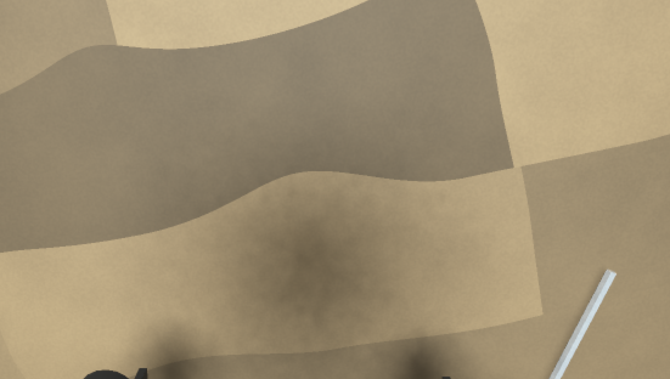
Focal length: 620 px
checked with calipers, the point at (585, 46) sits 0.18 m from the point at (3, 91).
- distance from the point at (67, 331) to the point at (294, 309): 0.08 m.
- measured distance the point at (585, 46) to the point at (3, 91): 0.18 m.
